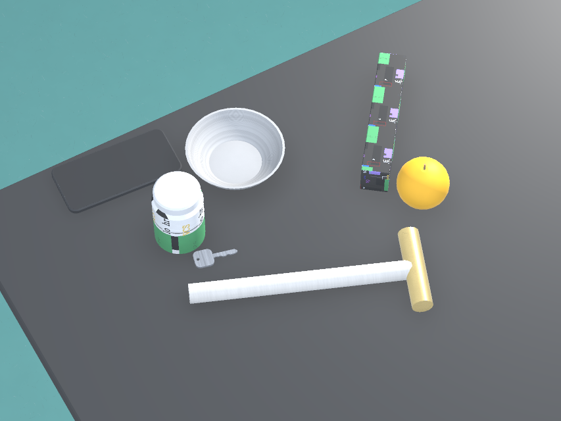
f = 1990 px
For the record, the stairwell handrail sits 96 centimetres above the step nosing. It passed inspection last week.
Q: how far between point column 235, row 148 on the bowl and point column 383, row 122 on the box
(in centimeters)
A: Approximately 20 centimetres.
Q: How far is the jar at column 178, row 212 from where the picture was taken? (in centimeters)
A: Approximately 244 centimetres.
